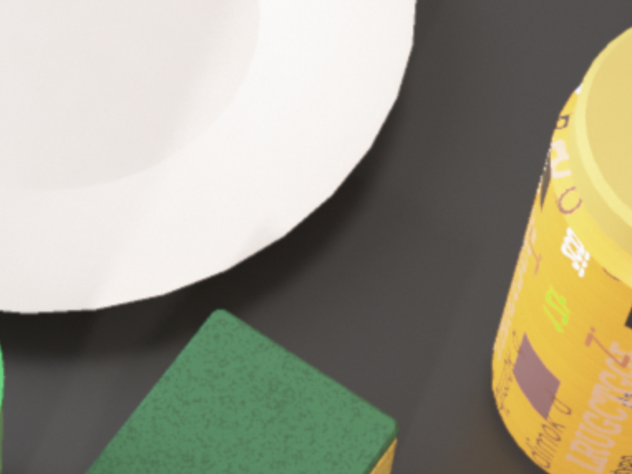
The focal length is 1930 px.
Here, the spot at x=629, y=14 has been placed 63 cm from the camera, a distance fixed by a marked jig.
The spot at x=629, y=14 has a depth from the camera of 63 cm.
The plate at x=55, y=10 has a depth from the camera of 62 cm.
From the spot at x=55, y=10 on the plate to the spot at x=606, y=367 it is 23 cm.
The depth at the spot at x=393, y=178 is 60 cm.
